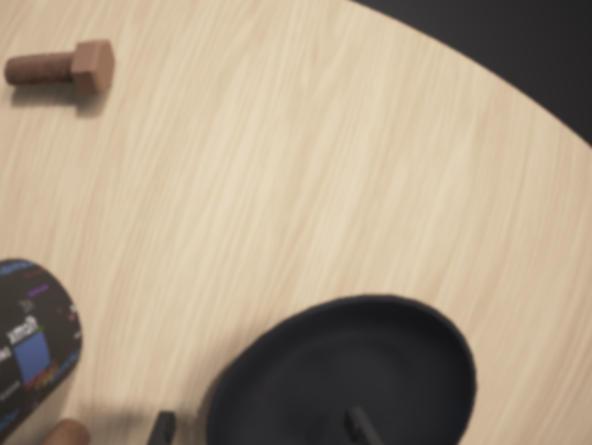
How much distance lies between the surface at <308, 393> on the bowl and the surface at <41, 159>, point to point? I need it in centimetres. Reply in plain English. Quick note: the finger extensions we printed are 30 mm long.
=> Approximately 18.1 cm.
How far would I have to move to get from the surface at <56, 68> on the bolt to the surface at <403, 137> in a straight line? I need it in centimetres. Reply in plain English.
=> 17.1 cm
